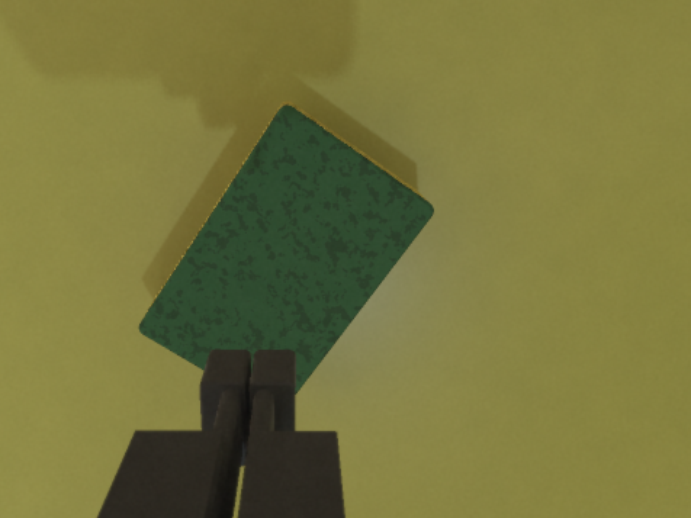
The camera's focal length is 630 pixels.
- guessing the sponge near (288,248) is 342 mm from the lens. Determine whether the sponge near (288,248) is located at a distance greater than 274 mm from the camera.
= nope
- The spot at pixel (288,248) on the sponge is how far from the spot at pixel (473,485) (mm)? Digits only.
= 162
